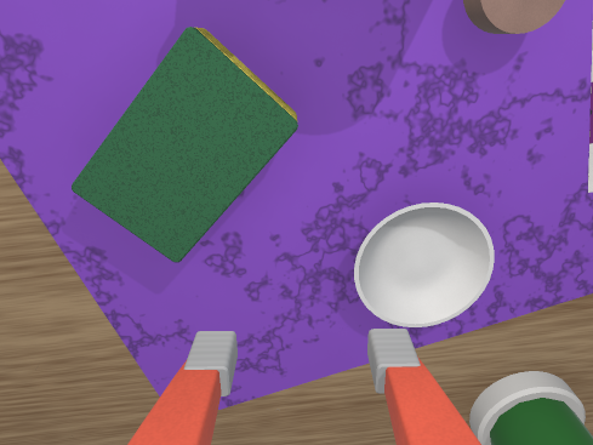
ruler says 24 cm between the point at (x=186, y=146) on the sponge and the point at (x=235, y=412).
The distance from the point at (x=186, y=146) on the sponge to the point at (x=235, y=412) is 24 cm.
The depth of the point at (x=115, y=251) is 31.5 cm.
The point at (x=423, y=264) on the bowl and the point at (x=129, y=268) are 21.1 cm apart.
